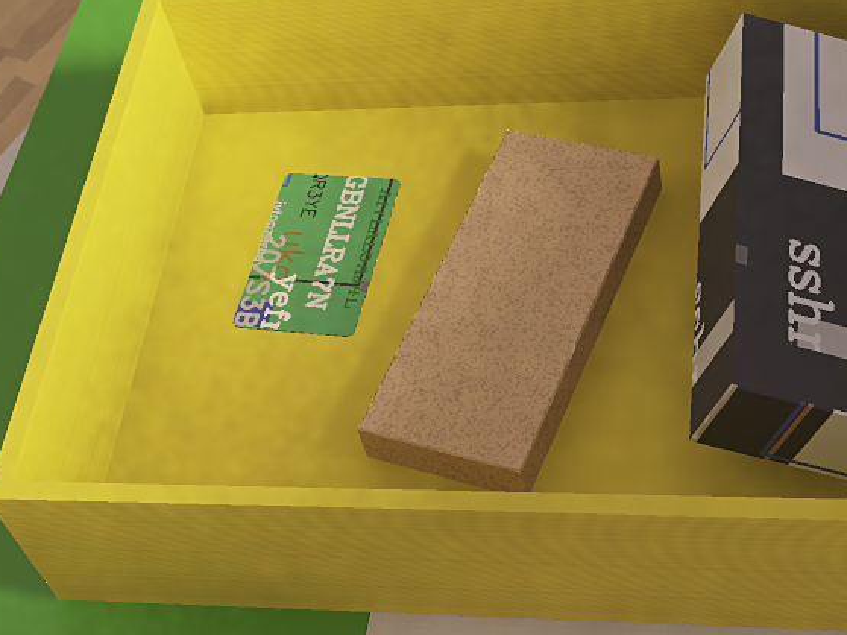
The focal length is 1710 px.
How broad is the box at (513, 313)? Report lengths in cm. 6.9 centimeters
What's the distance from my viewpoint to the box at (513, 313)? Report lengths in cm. 66.9 centimeters
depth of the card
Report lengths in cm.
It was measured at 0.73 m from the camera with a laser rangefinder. 73 centimeters
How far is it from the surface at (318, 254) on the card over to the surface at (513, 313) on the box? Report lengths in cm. 10.5 centimeters
